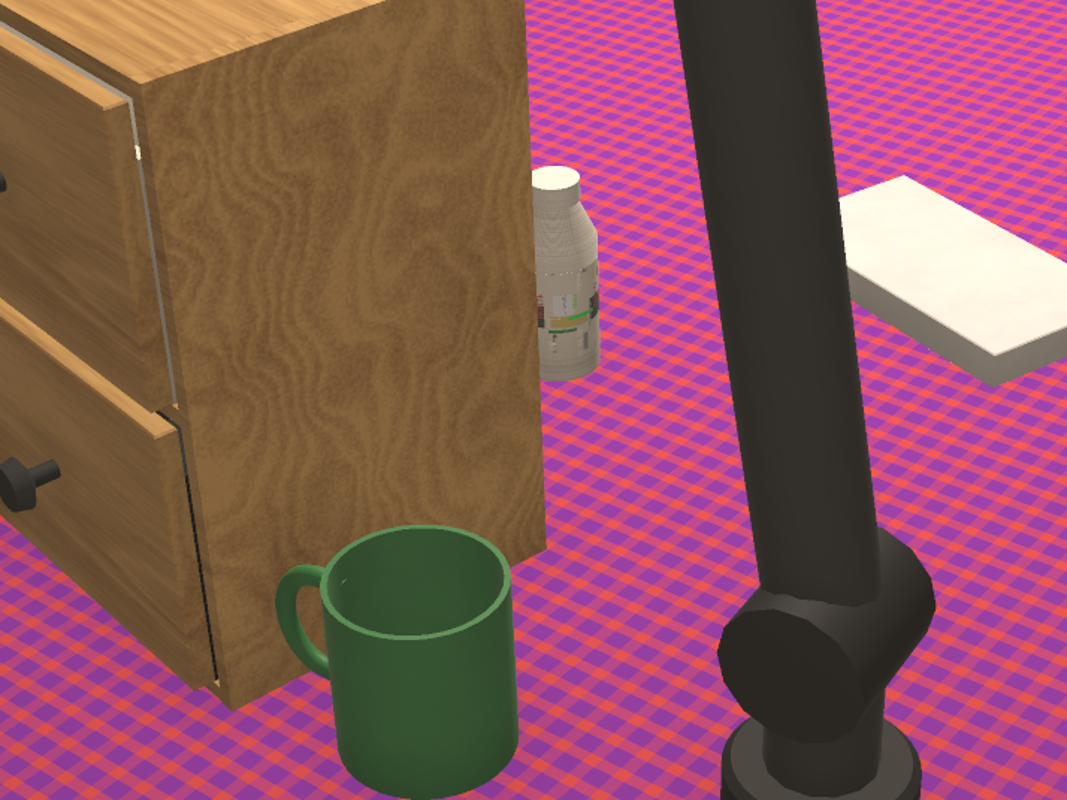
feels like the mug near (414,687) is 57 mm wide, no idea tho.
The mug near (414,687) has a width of 90 mm.
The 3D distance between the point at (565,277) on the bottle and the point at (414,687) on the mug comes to 363 mm.
